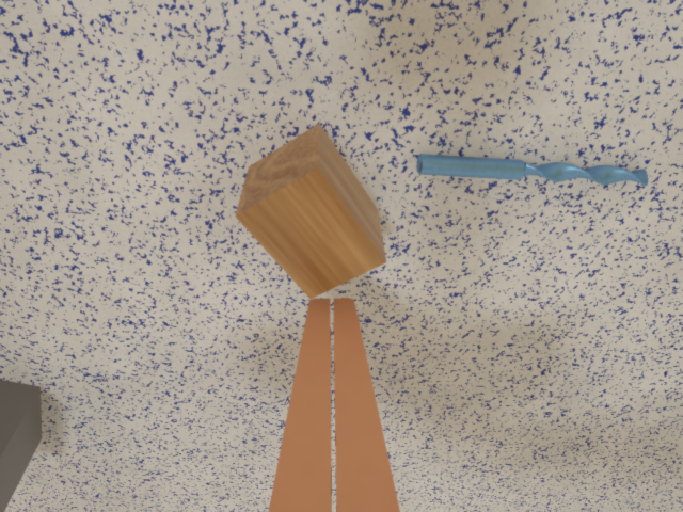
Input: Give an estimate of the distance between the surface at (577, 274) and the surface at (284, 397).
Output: 5.8 in
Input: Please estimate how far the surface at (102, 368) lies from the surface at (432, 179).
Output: 6.8 in
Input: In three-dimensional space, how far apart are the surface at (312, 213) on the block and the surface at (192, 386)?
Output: 5.5 in
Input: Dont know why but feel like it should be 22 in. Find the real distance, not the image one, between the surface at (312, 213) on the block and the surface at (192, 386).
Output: 5.5 in
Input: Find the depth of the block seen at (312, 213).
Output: 5.4 in
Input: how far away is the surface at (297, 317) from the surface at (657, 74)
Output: 6.1 in
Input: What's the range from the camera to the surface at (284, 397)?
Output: 9.5 in
